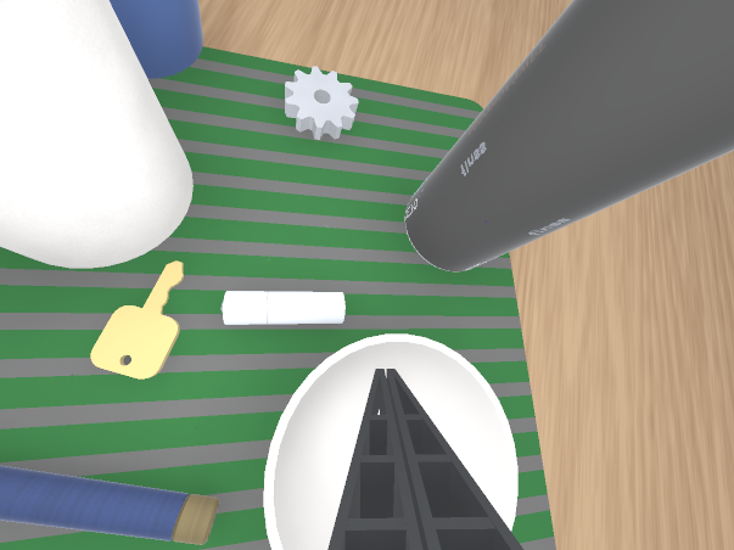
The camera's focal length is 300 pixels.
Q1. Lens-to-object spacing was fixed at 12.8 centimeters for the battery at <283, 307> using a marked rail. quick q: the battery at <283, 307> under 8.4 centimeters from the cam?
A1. No

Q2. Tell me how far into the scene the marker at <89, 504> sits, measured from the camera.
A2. Approx. 9.8 centimeters

